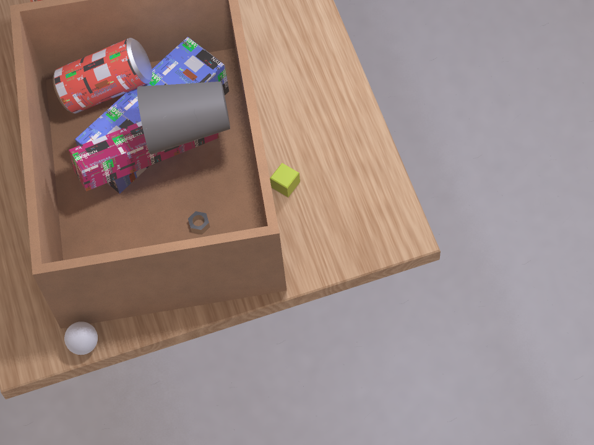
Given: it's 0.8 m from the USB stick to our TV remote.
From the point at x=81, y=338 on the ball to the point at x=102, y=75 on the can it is 0.36 m.
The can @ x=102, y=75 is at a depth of 1.83 m.
